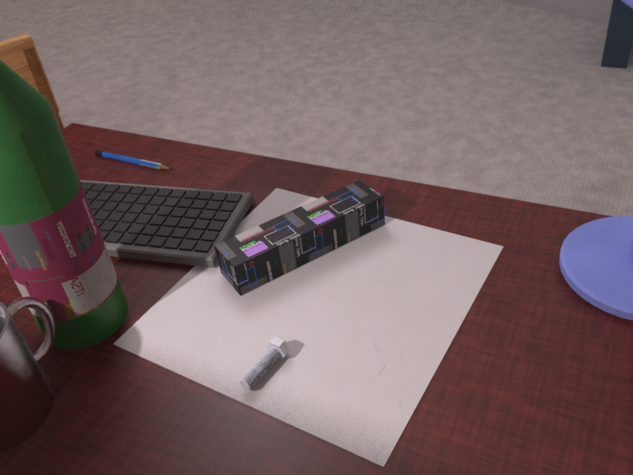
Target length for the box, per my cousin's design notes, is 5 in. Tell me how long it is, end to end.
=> 7.7 in.
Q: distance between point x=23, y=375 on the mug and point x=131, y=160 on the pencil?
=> 17 in.
